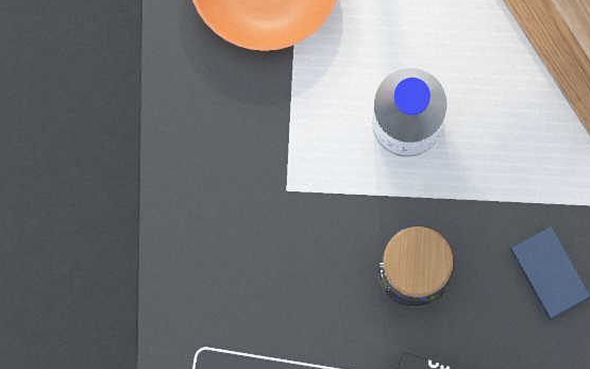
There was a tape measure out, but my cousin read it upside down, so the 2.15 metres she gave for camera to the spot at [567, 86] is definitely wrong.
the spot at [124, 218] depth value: 3.34 metres
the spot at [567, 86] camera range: 2.67 metres
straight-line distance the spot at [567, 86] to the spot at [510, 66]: 0.06 metres
